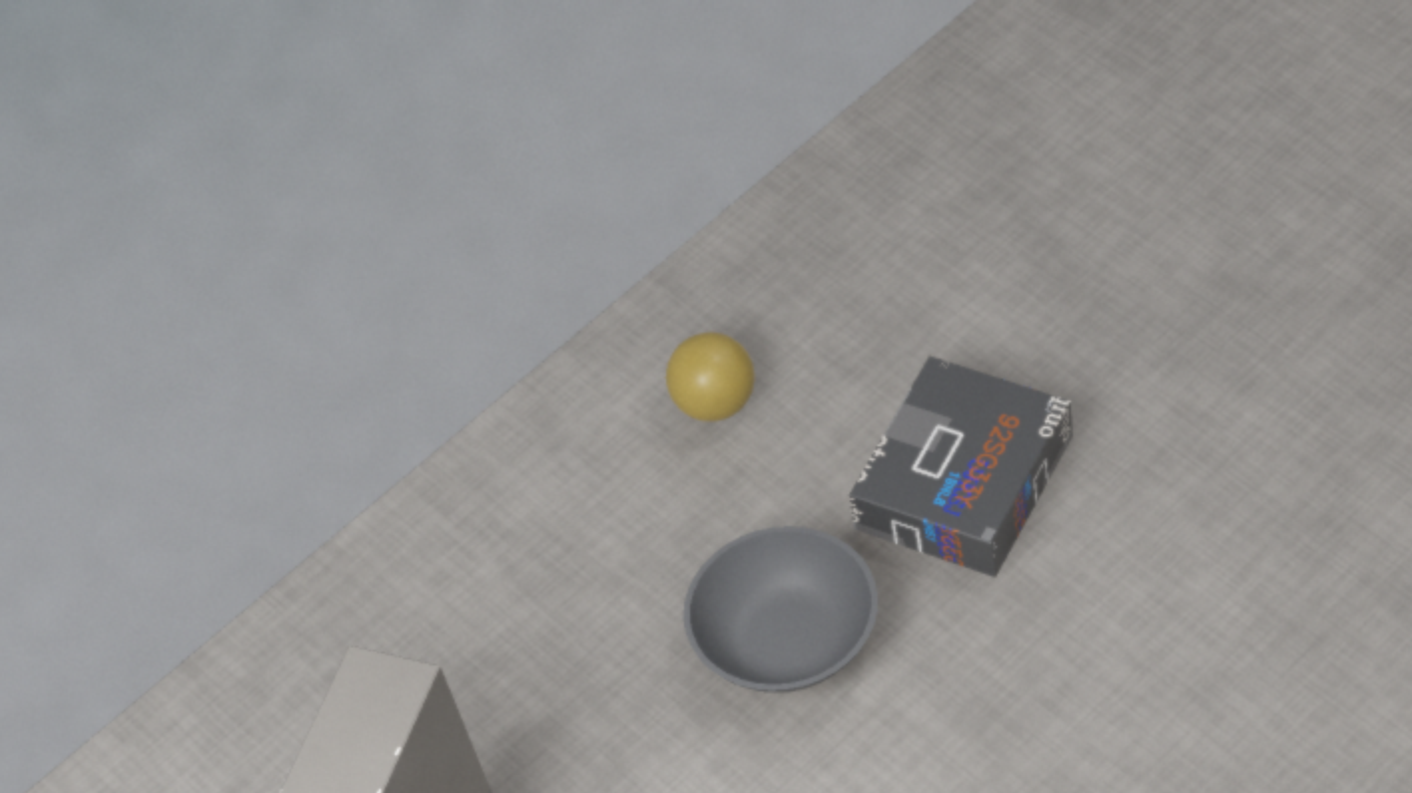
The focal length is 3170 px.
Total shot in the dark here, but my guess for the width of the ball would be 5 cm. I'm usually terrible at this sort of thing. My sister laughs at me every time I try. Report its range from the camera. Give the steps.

True size ≈ 4.2 cm
Opposite edges: (667, 377), (754, 377)
Apparent size = 754 - 667 = 87 px
Distance from the camera = focal length * true size / apparent size = 3170 * 4.2 / 87 = 153.0 cm
